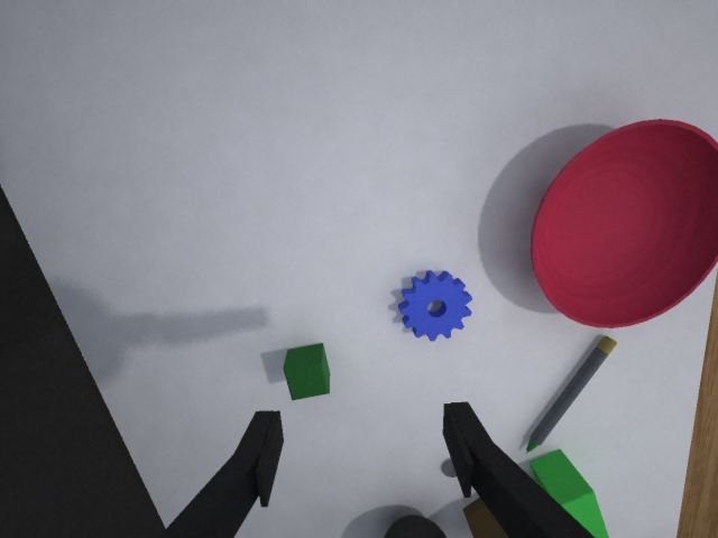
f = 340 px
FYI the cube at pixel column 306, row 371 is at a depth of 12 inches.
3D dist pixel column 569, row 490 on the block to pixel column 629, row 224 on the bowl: 11 inches.
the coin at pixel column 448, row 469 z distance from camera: 15.5 inches.
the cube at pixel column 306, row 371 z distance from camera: 12 inches.
